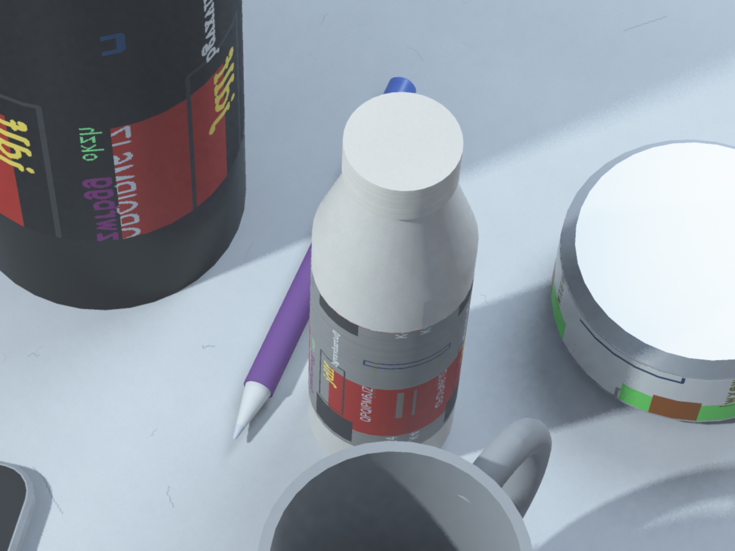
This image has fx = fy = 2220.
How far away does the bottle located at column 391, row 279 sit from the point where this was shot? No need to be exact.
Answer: 23 inches
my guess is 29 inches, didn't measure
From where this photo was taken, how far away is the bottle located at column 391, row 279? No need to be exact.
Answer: 23 inches
